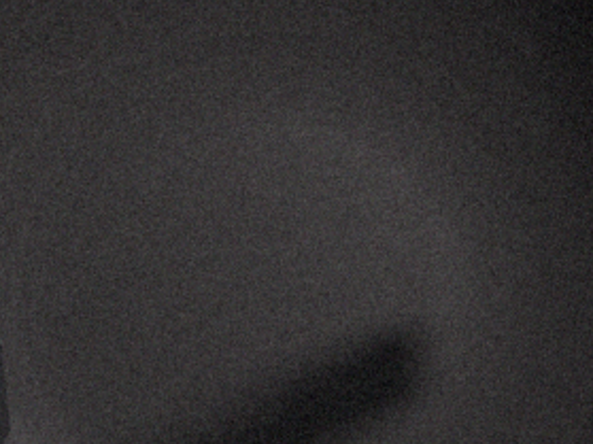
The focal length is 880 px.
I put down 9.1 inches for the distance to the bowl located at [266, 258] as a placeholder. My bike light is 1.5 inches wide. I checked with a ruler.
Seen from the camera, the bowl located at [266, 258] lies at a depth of 7.4 inches.
